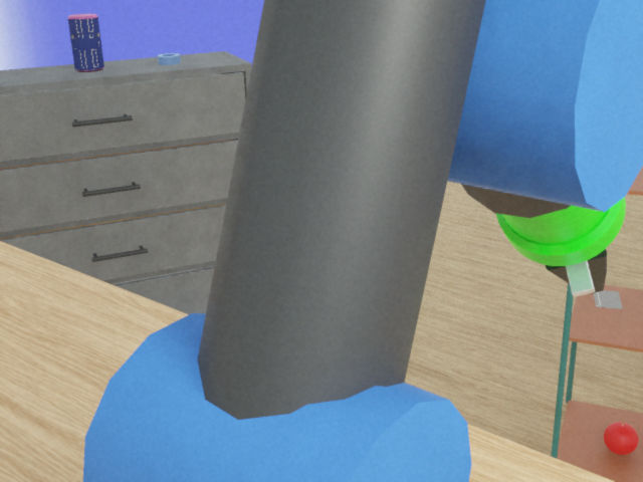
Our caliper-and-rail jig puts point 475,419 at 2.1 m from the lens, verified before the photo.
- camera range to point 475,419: 2.1 m.
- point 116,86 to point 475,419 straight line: 1.25 m.
